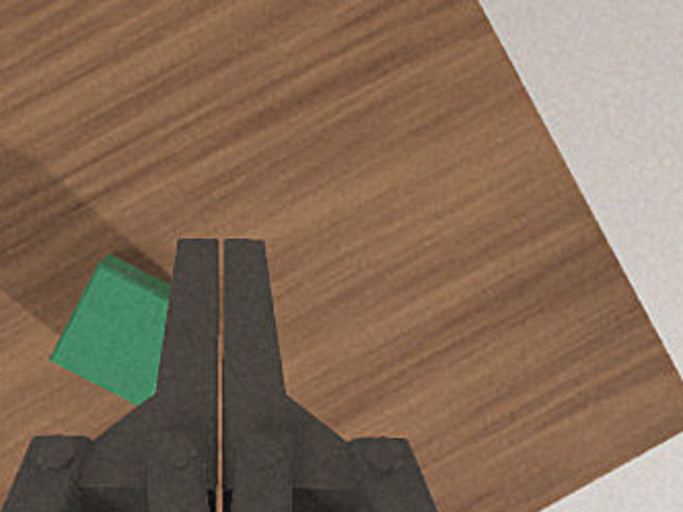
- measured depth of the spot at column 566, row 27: 126 centimeters
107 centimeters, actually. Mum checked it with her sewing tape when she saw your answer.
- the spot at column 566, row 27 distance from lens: 107 centimeters
